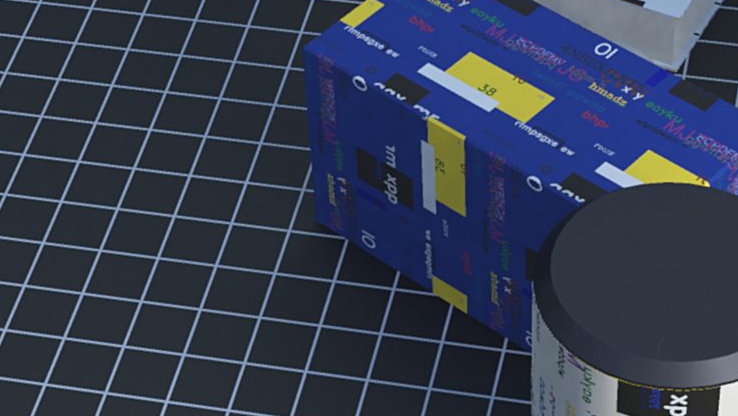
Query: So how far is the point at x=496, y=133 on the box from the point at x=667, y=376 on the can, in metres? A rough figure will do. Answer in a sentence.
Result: The segment joining the point at x=496, y=133 on the box and the point at x=667, y=376 on the can has a length of 0.14 m.
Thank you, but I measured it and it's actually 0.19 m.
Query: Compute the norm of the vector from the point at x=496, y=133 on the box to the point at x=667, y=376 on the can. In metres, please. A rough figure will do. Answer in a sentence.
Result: Measured in 3D, the distance from the point at x=496, y=133 on the box to the point at x=667, y=376 on the can is 0.19 m.
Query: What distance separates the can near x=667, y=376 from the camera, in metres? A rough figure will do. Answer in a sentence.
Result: The camera sees the can near x=667, y=376 at a depth of 0.72 m.
